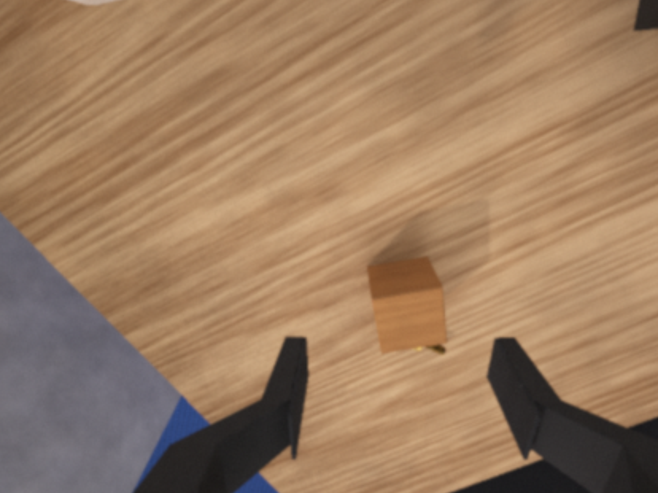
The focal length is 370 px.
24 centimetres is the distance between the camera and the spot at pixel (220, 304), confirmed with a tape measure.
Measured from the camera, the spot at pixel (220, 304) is 24 centimetres away.
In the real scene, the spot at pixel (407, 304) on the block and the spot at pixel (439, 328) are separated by 2.5 centimetres, point to point.
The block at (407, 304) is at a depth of 19.2 centimetres.
